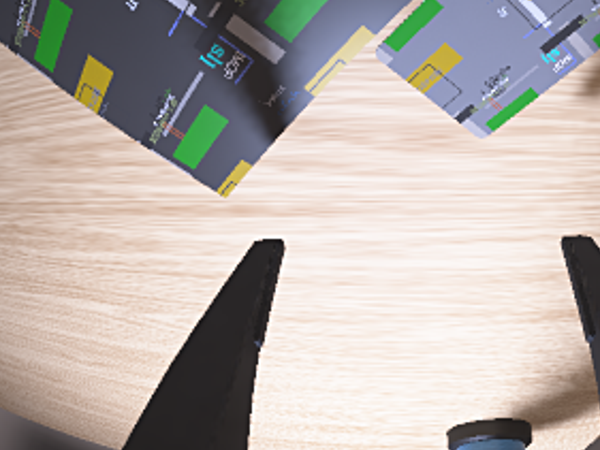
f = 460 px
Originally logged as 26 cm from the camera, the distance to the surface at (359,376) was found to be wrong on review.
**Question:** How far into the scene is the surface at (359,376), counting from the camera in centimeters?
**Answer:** Around 34 cm.

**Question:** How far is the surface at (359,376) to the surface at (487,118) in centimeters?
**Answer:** Around 24.5 cm.

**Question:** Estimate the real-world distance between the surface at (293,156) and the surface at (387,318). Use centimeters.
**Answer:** Around 12.9 cm.

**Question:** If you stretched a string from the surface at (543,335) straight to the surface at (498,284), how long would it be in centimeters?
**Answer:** Around 7.4 cm.

